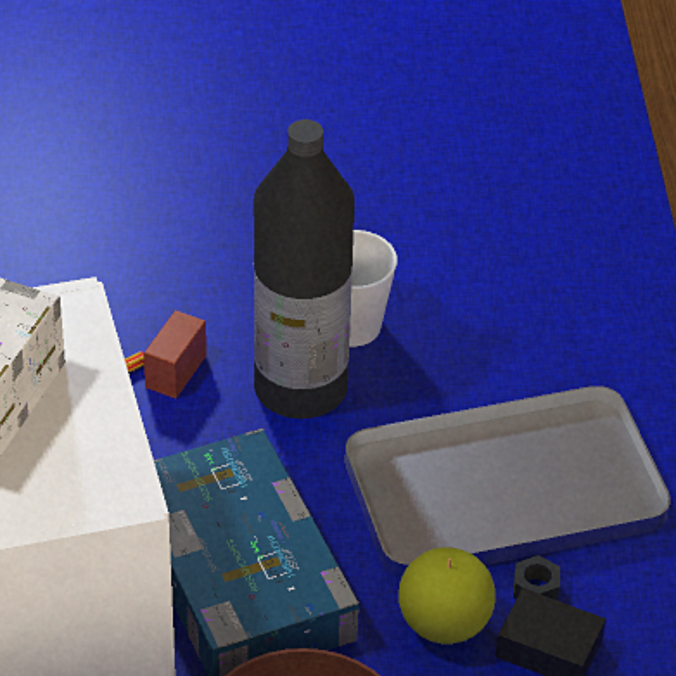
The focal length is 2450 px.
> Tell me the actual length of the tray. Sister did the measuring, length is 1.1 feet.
1.1 feet.
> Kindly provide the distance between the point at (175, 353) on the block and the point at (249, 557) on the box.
Around 1 foot.
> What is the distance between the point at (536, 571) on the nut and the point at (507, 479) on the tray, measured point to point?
Around 0.5 feet.
